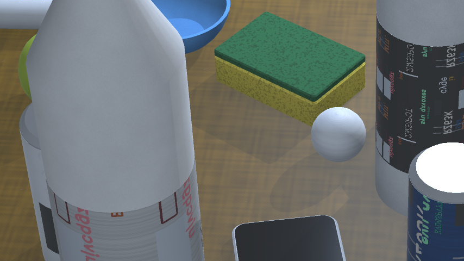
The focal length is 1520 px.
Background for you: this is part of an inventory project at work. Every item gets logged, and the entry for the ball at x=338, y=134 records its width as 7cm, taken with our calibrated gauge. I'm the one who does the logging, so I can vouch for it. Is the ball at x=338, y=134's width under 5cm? No
